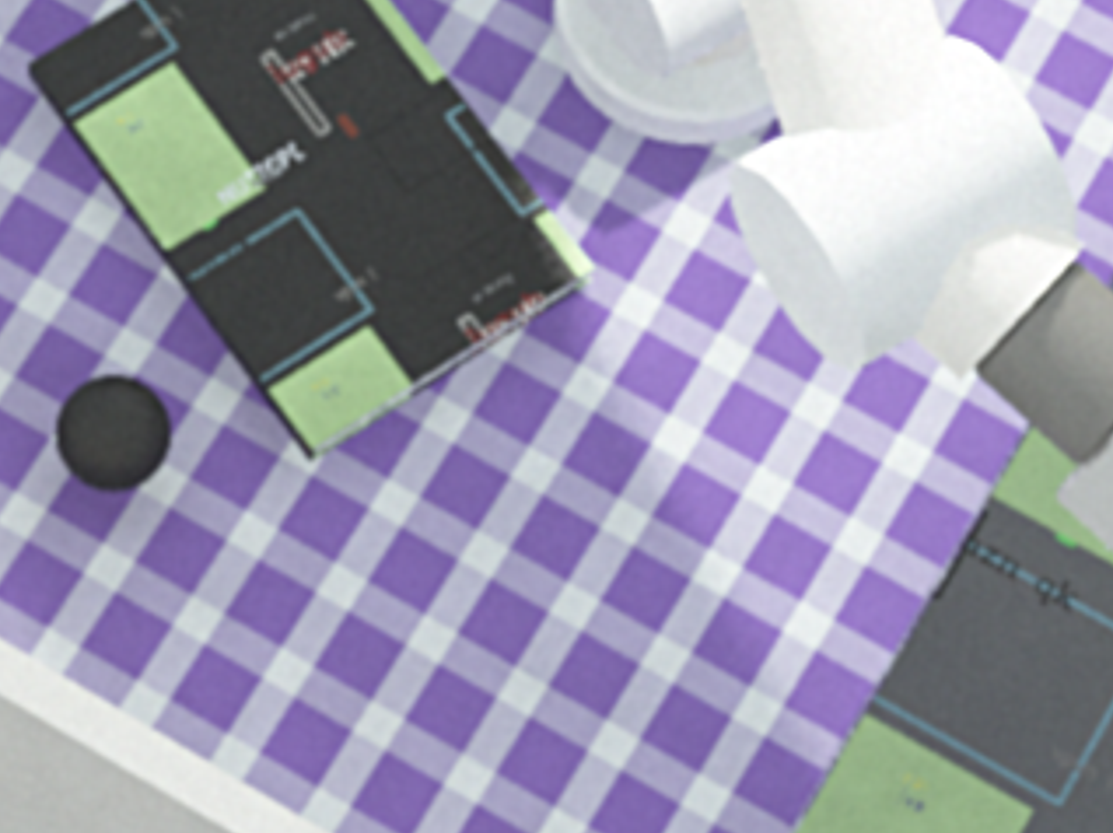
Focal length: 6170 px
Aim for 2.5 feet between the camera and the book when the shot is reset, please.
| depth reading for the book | 10 feet |
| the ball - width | 0.2 feet |
